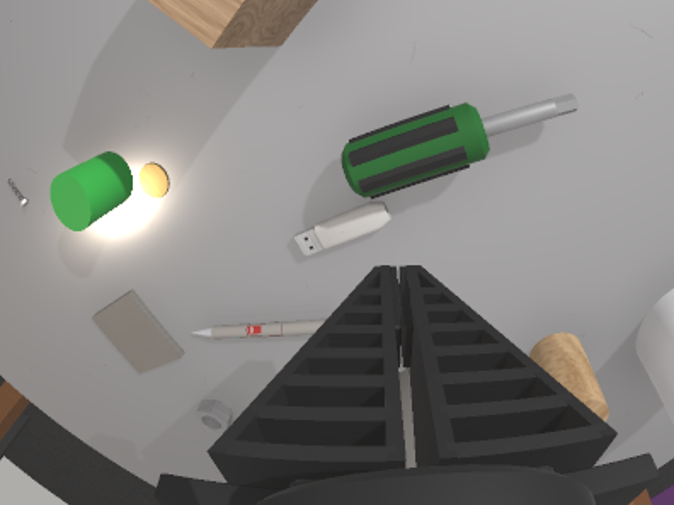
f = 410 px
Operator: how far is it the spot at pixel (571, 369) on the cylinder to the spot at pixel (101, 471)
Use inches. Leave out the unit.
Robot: 111.2
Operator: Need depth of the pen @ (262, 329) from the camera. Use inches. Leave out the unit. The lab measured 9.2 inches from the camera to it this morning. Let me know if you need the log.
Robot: 9.2
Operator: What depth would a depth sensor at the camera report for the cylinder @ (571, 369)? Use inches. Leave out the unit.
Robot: 7.1
